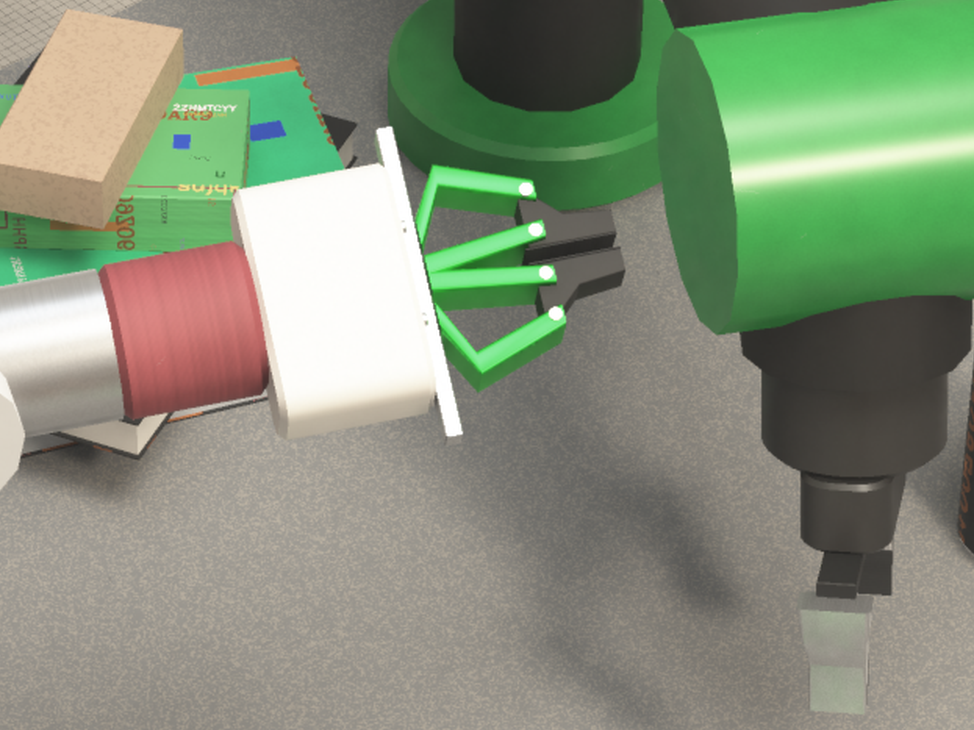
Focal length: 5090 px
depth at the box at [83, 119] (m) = 2.07
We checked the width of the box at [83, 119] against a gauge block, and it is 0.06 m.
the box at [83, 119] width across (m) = 0.06
